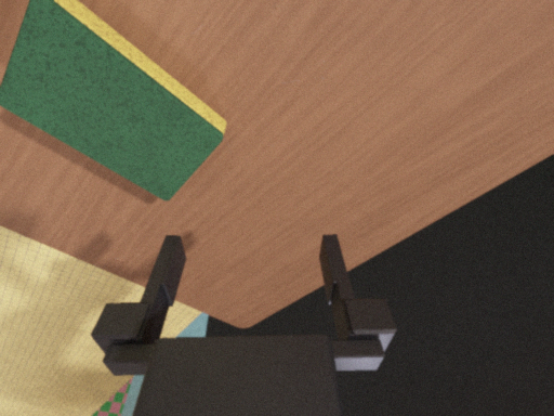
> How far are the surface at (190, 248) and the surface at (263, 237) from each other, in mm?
approximately 74 mm
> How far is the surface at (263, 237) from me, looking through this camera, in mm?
approximately 277 mm
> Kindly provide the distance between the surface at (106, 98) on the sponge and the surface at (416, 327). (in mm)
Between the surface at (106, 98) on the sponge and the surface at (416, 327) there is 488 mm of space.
488 mm
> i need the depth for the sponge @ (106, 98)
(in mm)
approximately 148 mm
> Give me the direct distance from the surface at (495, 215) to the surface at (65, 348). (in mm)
approximately 626 mm
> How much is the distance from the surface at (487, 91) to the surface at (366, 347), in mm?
approximately 180 mm
